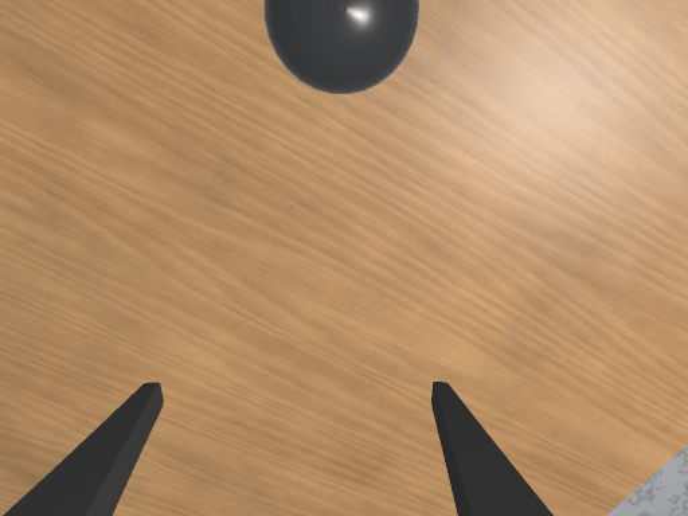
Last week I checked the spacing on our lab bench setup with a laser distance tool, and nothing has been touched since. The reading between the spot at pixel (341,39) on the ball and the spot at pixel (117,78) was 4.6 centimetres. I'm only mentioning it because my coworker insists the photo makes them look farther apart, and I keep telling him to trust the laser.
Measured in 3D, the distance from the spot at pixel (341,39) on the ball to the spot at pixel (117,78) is 4.6 centimetres.
